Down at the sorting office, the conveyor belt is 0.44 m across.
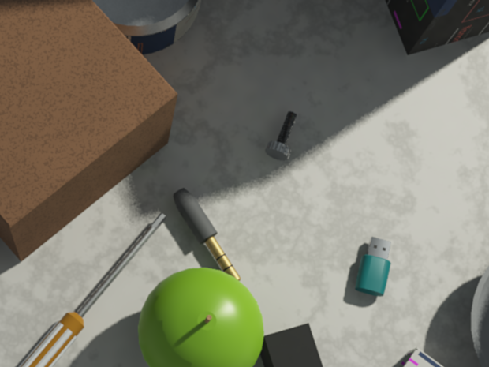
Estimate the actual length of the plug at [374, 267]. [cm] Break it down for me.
Distance from the camera ≈ 56.6 cm
Opposite edges: (369, 293), (380, 238)
Size in pixels = √((380 - 369)² + (293 - 238)²) = 56 px
Focal length ≈ 980 px
Real size = distance from the camera × size in pixels / focal length = 56.6 × 56 / 980 = 3.2 cm
